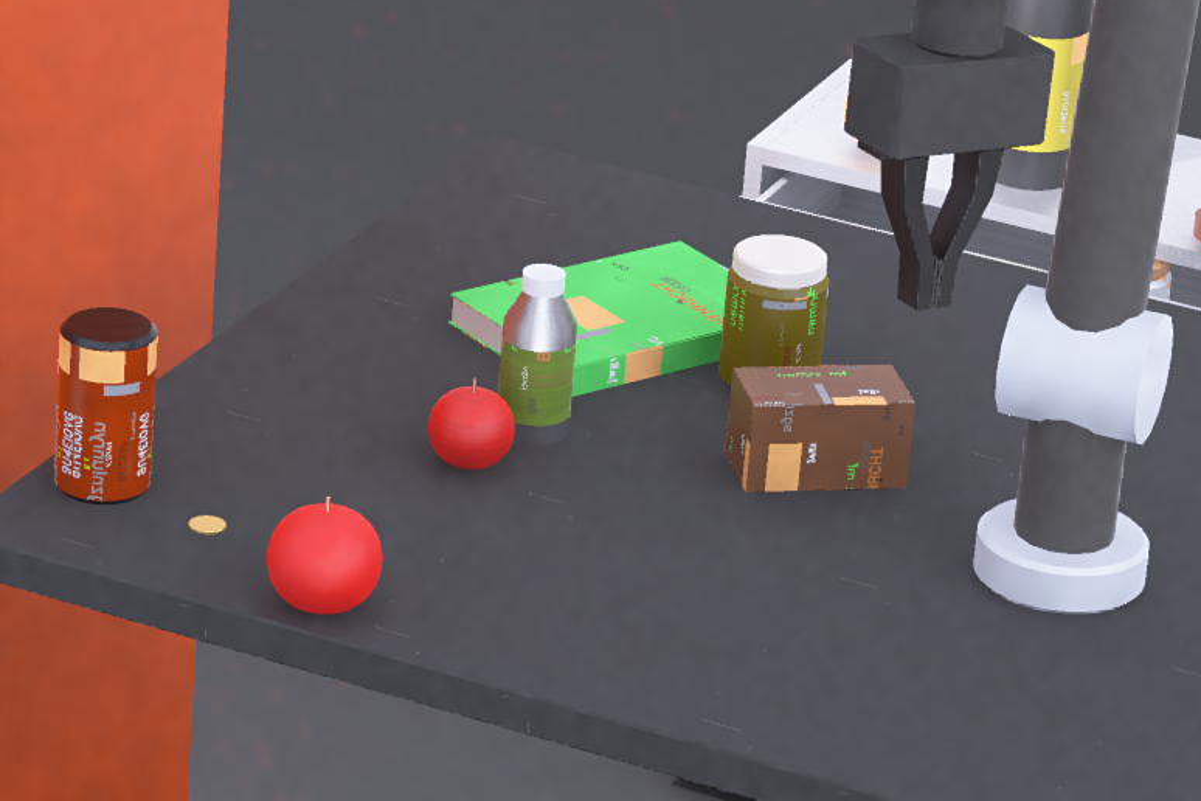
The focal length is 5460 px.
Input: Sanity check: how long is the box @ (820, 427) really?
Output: ~0.4 feet.
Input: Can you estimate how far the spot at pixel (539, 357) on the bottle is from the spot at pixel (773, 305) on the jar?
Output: ~0.6 feet.
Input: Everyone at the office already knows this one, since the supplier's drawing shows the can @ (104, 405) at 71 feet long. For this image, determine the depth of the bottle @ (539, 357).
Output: ~12.6 feet.
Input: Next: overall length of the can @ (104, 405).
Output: Roughly 0.4 feet. The 71 feet figure must have the wrong number or unit.
